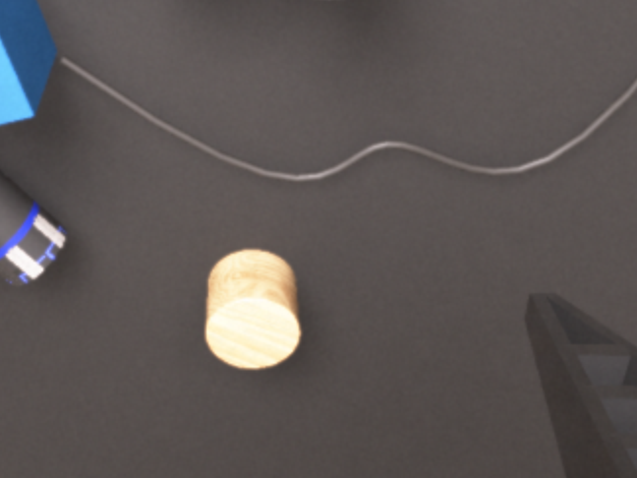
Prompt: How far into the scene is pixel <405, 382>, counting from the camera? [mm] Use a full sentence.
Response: The camera sees pixel <405, 382> at a depth of 506 mm.

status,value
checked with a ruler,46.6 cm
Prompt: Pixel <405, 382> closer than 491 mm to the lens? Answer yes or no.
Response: yes

